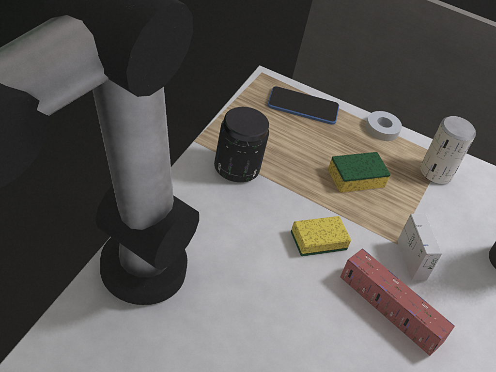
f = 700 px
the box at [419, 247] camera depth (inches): 45
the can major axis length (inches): 5
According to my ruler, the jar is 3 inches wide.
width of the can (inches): 2
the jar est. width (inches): 3
